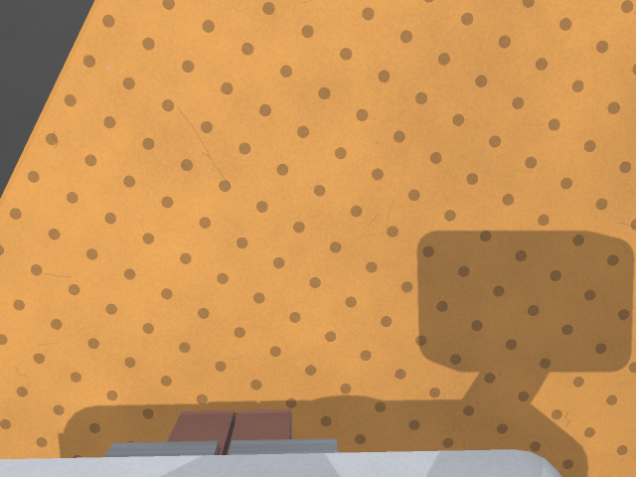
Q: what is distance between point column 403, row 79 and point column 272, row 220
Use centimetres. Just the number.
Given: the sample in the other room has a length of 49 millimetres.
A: 5.2
